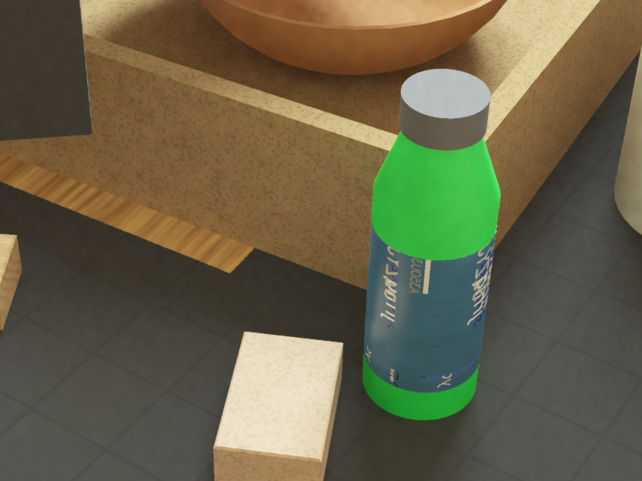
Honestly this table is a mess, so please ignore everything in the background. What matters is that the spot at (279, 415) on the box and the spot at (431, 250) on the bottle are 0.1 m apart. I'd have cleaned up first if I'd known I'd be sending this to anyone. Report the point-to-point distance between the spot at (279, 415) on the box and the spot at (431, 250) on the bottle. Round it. 0.1 m
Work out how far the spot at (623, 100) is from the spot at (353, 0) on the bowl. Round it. approximately 0.19 m
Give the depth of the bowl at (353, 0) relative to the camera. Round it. approximately 0.93 m
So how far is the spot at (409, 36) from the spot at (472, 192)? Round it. approximately 0.23 m
